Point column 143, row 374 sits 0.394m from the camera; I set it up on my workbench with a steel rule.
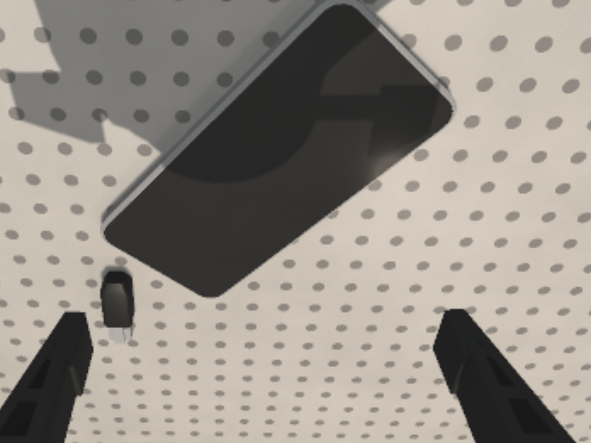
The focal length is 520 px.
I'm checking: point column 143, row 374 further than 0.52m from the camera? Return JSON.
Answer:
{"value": false}
